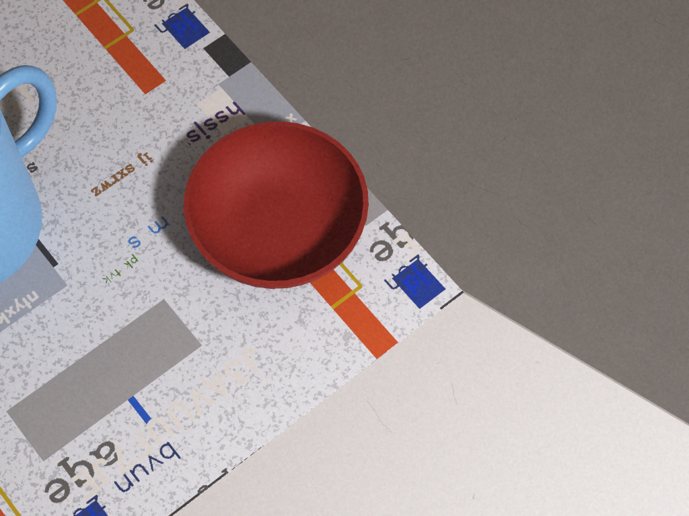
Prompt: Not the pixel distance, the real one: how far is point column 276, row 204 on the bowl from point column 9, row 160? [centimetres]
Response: 15.5

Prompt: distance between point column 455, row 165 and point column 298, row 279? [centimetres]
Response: 114.8

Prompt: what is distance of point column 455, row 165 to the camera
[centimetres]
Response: 184.6

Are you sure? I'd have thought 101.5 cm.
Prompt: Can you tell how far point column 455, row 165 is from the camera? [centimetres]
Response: 184.6

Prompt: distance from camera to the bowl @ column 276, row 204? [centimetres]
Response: 76.9

